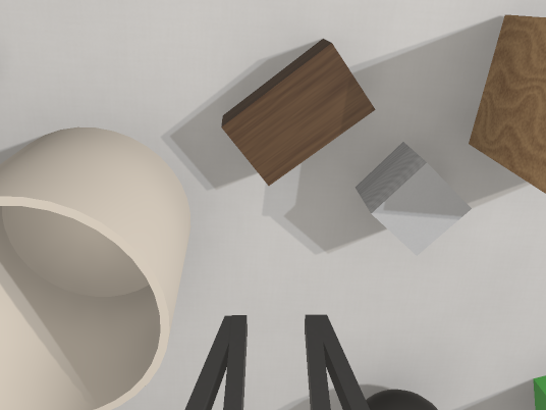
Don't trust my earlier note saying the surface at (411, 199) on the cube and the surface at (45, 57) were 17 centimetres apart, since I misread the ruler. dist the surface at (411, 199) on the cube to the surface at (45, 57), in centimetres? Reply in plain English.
Close to 16.4 centimeters.
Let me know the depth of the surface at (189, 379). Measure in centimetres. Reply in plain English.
27.3 centimeters.
